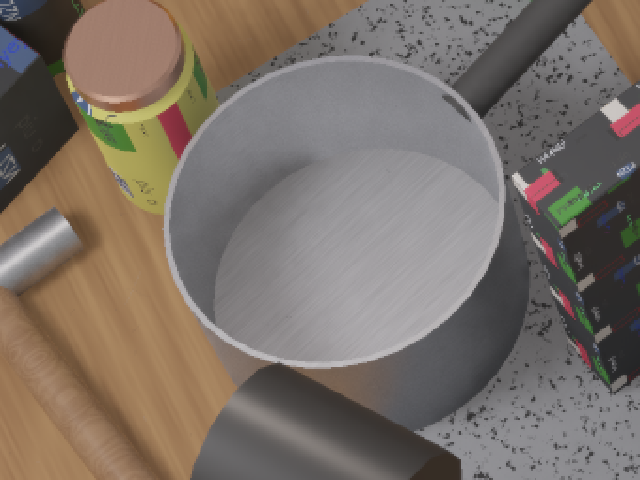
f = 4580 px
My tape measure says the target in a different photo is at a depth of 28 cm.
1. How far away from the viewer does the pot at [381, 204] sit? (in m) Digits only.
2.33
